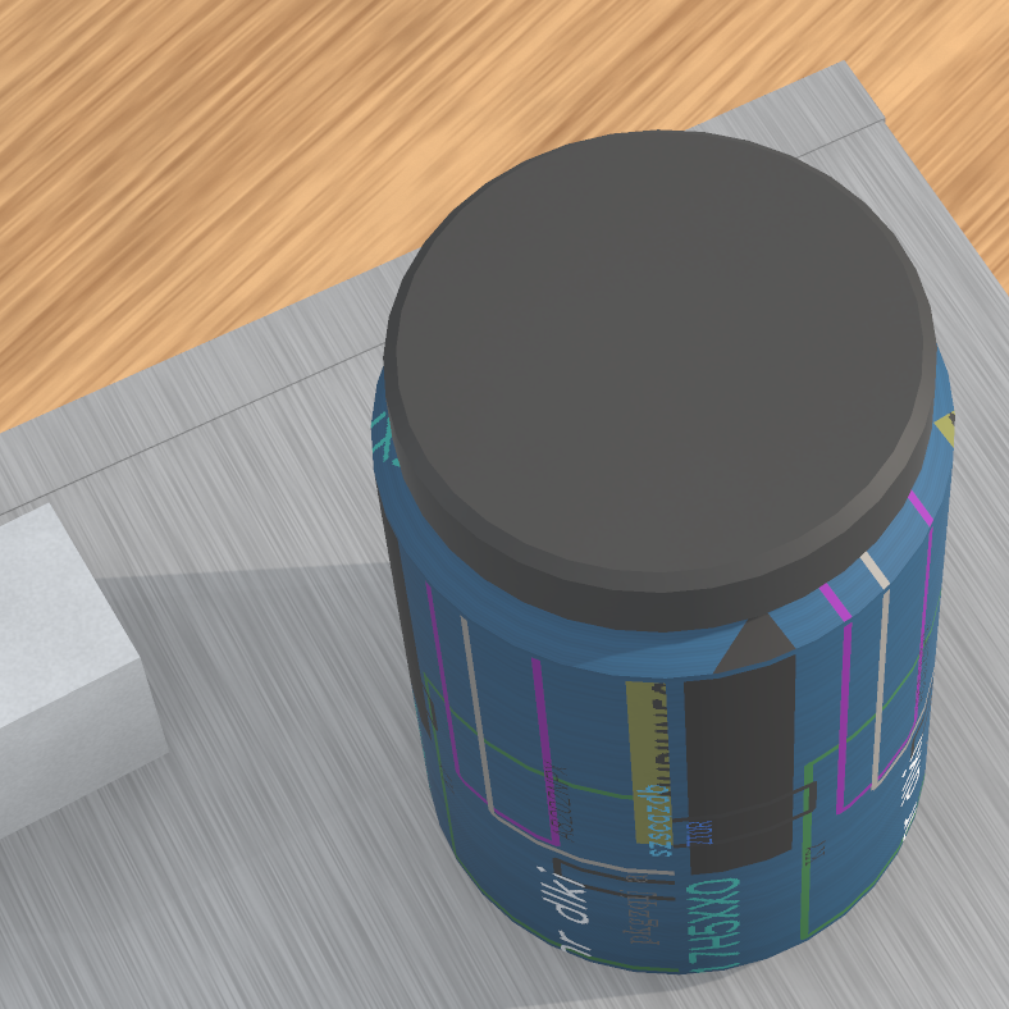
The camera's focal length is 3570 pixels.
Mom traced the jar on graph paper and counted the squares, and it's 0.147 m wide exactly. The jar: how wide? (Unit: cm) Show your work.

True size = 14.7 cm, as given
So the width is 14.7 cm.
